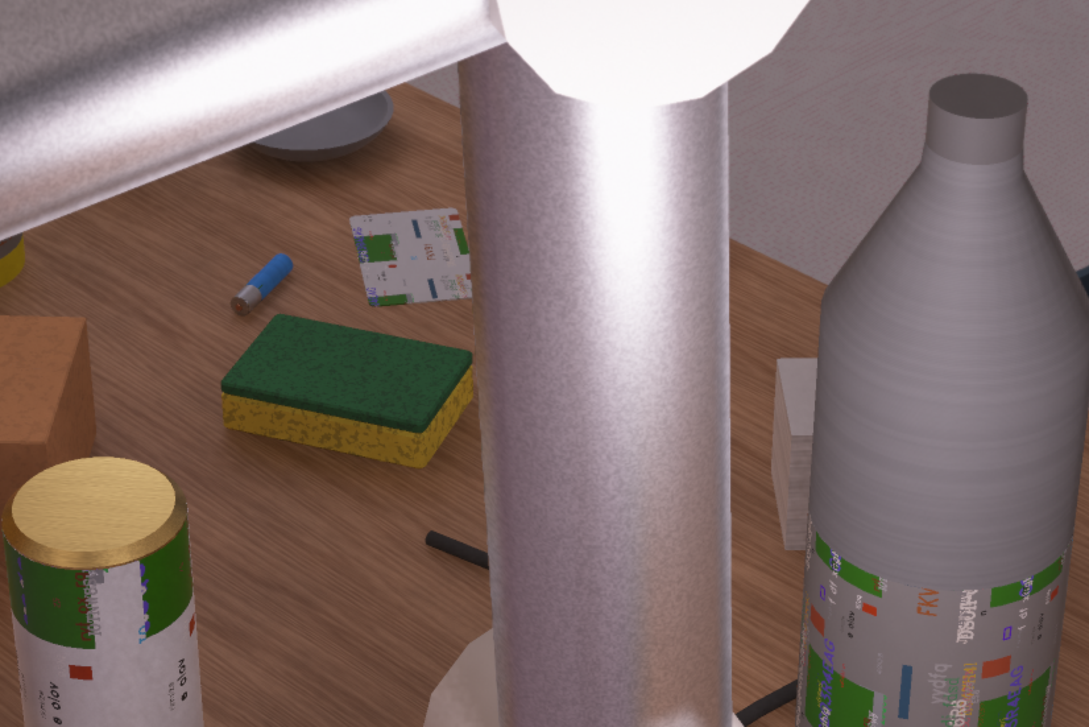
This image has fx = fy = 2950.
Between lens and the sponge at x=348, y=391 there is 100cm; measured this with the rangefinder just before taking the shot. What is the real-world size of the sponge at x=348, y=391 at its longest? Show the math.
Depth = 100.0 cm (your figure)
Edges: (233, 367), (460, 413)
Apparent size = sqrt((460 - 233)^2 + (413 - 367)^2) = 232 px
True size = depth * apparent size / focal length = 100.0 * 232 / 2950 = 7.9 cm
